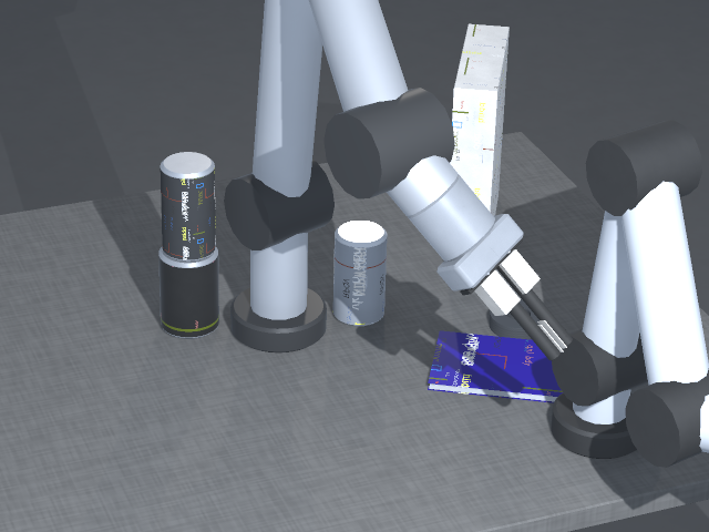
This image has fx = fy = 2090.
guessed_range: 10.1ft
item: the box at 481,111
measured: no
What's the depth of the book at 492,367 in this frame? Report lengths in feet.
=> 8.4ft
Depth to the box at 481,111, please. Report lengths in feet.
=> 8.8ft
